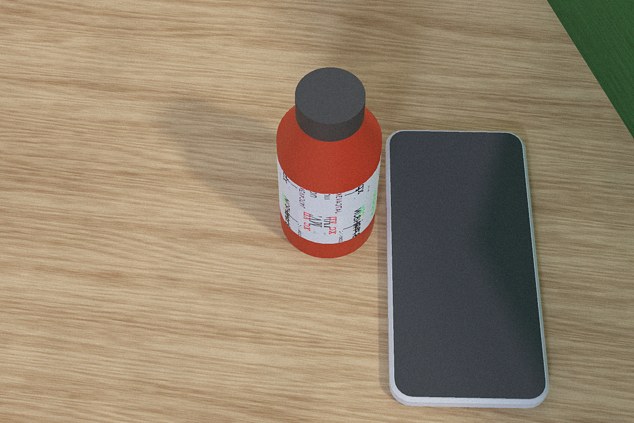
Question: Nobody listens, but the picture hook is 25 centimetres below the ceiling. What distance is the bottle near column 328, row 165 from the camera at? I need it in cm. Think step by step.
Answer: Actual size: about 4.6 cm
Endpoints: (277, 162), (380, 162)
Size in pixels = 380 - 277 = 103 px
Focal length: about 1050 px
Depth = focal length * actual size / size in pixels = 1050 * 4.6 / 103 = 46.9 cm
